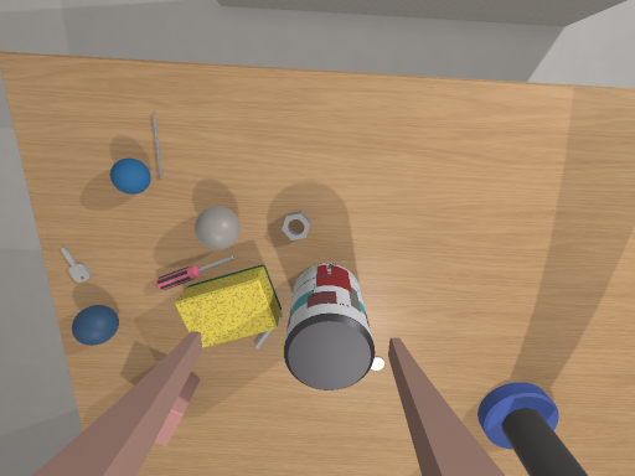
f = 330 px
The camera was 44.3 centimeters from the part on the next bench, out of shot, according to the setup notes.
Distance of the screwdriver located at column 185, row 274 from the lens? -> About 34.4 centimeters.
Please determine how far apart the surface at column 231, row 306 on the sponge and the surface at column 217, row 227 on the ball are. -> About 8.3 centimeters.
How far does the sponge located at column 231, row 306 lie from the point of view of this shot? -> About 32.6 centimeters.
